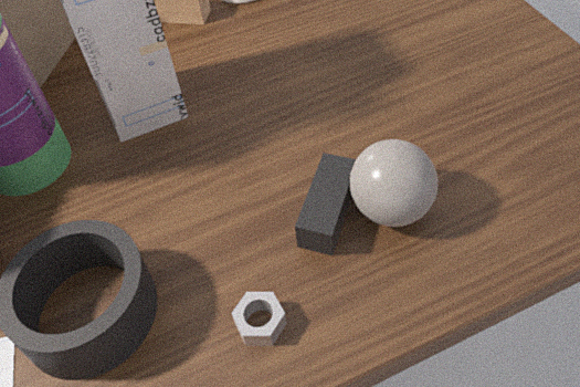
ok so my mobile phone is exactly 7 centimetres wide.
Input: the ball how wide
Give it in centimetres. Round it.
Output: 6 centimetres
